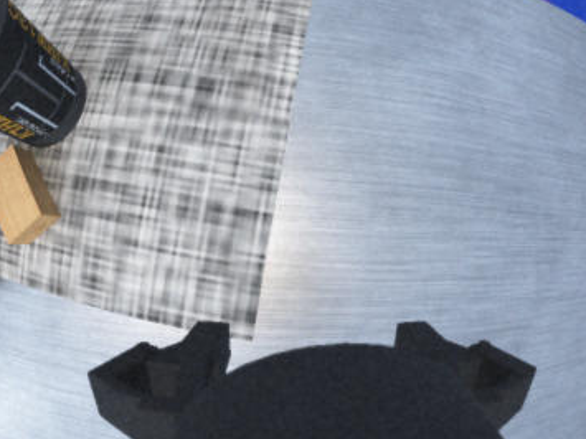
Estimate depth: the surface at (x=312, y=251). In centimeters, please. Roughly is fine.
19
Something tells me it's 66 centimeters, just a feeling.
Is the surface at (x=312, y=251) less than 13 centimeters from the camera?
No
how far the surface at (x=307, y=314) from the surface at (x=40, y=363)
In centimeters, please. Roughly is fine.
17
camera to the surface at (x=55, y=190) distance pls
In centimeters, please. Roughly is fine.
17
